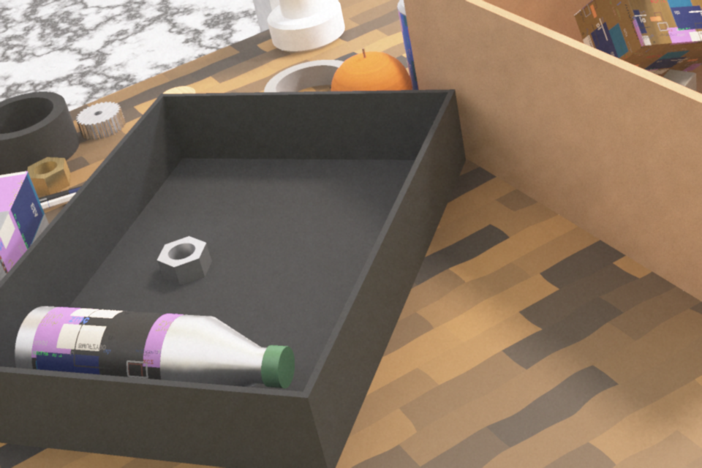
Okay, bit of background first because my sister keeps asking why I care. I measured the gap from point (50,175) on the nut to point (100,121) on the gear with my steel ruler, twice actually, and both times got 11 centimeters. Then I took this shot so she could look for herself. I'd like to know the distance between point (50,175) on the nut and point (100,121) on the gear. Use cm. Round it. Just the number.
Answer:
11
